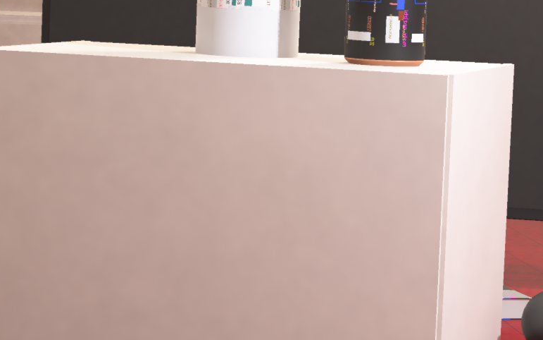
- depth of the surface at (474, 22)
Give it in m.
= 2.4
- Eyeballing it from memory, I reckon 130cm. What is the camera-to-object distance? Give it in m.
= 2.4
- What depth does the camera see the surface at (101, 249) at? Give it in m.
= 1.92
